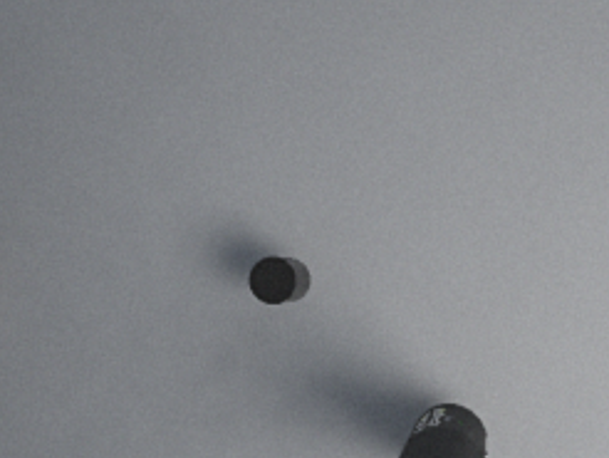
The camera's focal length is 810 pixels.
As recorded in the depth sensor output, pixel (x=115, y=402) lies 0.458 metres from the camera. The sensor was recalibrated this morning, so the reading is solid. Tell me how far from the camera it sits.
0.458 metres, as you mentioned.

